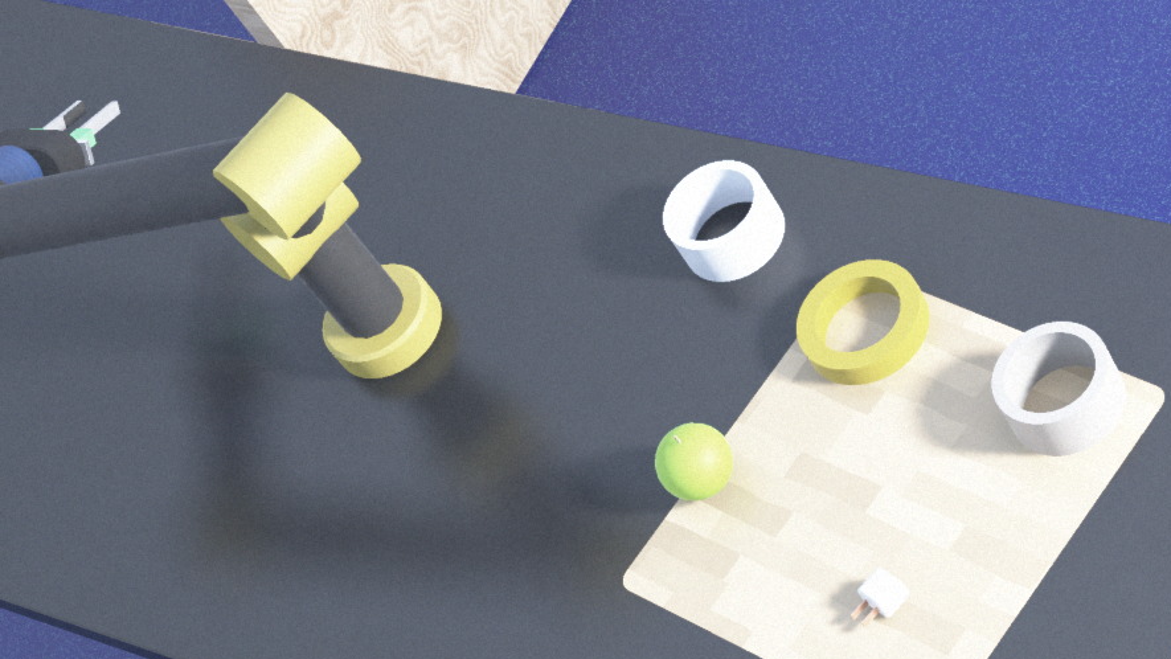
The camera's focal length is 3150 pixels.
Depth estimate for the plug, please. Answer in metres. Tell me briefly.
2.47 meters, roughly.
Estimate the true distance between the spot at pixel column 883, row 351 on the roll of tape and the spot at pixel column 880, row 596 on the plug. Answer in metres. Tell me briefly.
It comes to 0.23 meters.
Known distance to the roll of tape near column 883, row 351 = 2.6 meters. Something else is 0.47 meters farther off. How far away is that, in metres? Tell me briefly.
That would be 3.07 meters.
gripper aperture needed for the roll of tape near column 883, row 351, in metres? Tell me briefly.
0.11 meters wide.
